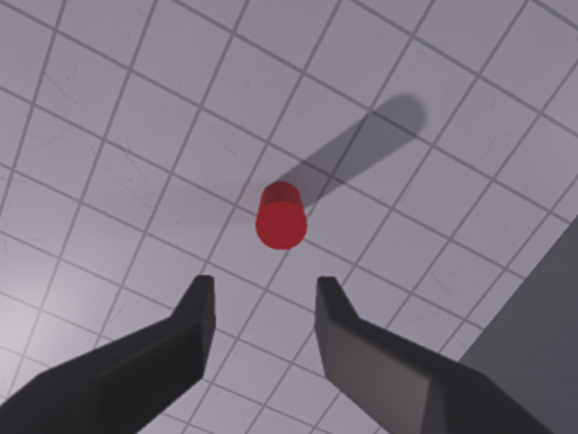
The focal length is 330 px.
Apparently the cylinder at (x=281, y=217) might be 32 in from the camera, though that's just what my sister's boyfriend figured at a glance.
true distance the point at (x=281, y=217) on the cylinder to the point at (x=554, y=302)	48.5 in
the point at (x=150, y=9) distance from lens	7.4 in
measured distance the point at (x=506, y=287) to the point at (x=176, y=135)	9.9 in
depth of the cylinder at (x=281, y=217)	6.8 in
